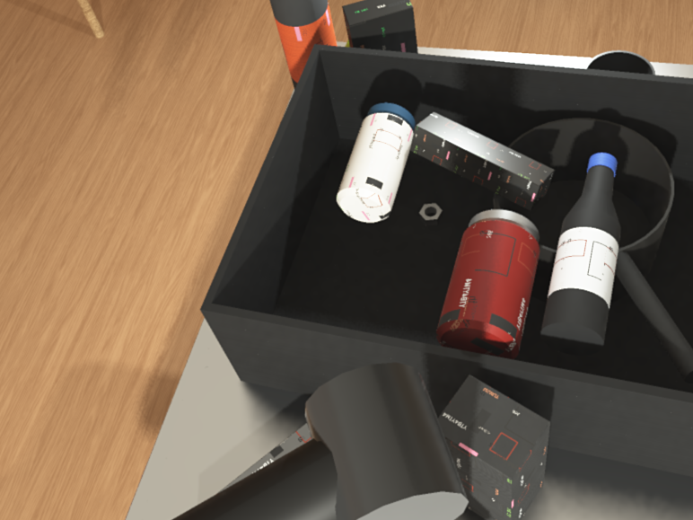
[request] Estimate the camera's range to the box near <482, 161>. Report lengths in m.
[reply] Somewhere near 0.961 m.
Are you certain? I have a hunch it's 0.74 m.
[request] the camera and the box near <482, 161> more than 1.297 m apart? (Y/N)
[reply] N
